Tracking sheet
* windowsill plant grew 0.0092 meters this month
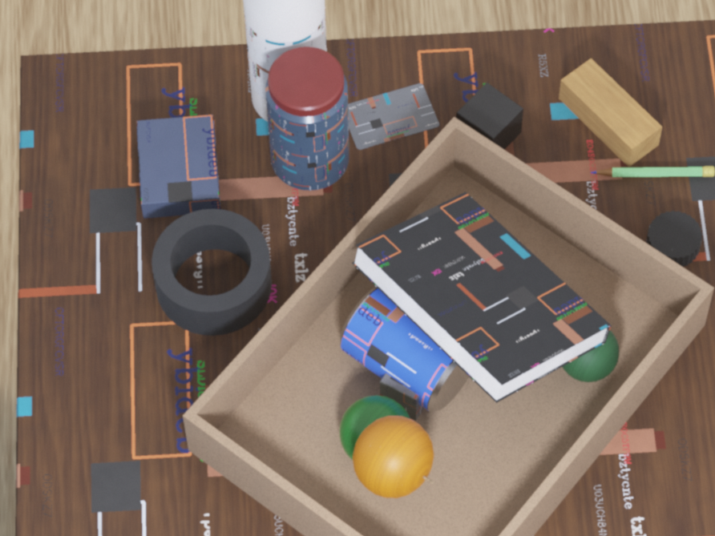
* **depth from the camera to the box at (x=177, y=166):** 2.37 meters
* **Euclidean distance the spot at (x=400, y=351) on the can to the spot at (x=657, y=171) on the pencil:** 0.34 meters
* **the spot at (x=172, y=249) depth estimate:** 2.3 meters
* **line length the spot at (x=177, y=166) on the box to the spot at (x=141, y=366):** 0.21 meters
